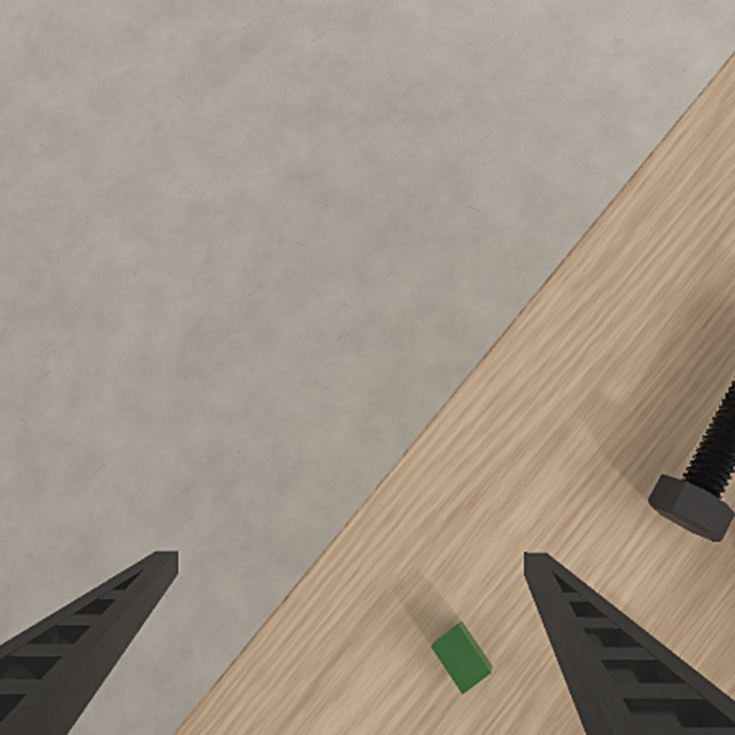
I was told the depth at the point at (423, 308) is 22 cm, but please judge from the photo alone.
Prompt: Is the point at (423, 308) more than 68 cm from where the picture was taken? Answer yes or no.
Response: Yes

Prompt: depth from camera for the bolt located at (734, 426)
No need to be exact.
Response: 32 cm

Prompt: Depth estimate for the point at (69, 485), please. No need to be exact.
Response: 109 cm

